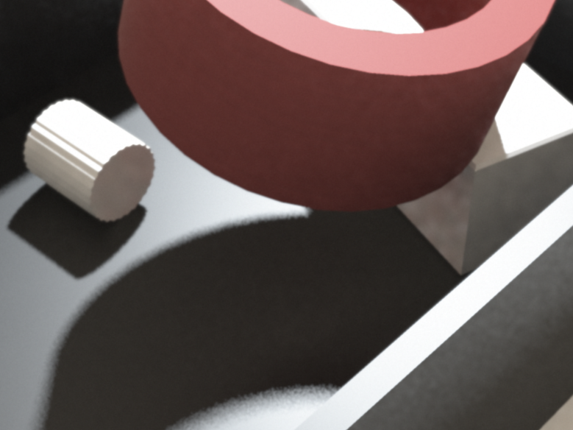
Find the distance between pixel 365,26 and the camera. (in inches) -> Its depth is about 15.5 in.
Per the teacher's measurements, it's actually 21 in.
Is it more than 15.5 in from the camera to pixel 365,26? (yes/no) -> Yes
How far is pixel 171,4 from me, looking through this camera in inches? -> 16.3 in from the camera.
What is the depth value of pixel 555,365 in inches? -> Depth: 17.3 in.
